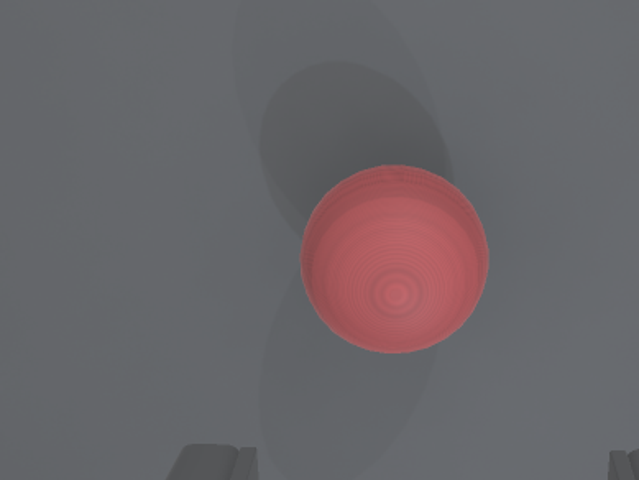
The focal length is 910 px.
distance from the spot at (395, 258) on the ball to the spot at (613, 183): 65 millimeters
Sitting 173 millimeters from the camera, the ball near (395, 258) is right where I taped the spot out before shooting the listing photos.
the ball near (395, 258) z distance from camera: 173 millimeters
